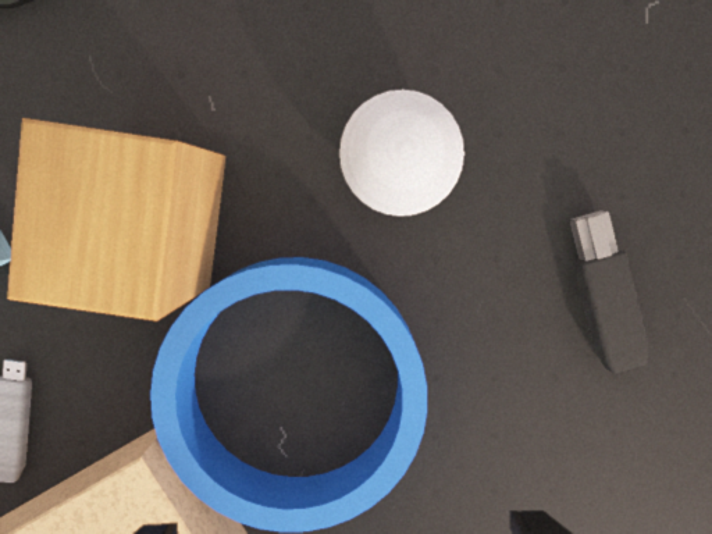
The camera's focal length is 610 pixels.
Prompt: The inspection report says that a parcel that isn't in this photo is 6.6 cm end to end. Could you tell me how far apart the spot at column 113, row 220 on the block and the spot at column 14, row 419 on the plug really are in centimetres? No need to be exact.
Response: 11 cm

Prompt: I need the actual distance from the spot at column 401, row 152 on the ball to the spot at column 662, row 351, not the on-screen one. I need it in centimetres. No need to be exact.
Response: 13 cm

